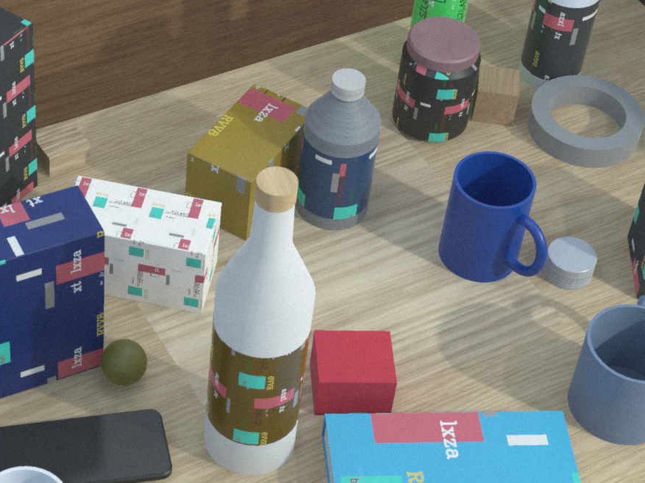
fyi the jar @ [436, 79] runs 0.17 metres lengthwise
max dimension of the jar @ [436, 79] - 0.17 metres.
